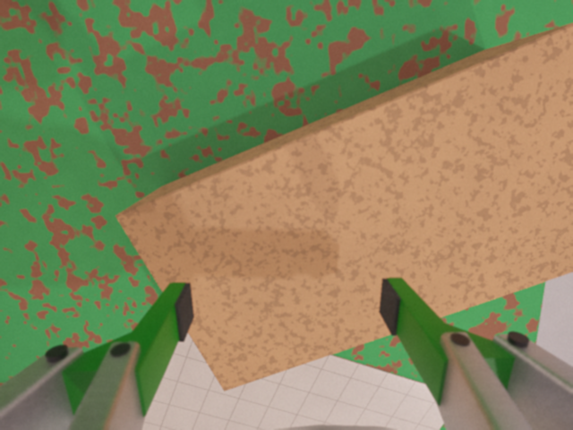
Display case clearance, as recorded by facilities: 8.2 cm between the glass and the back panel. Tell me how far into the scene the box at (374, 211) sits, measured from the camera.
~13.7 cm
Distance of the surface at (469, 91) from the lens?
~12.3 cm
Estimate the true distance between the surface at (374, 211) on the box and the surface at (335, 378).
~16.5 cm
